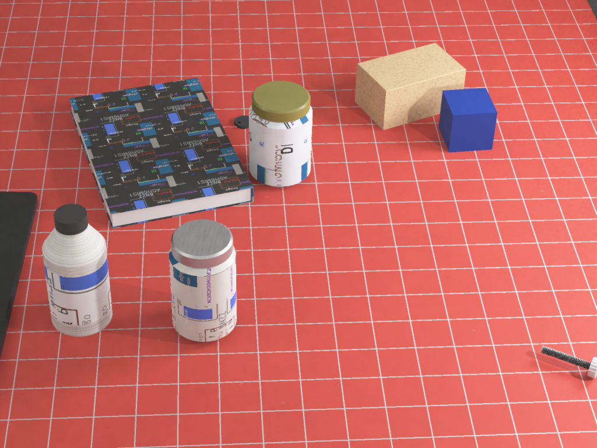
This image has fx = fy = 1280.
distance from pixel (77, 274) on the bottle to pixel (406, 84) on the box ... 492 mm.
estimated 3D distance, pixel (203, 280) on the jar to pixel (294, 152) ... 264 mm.
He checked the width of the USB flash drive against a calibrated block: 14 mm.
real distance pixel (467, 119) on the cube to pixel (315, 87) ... 217 mm.
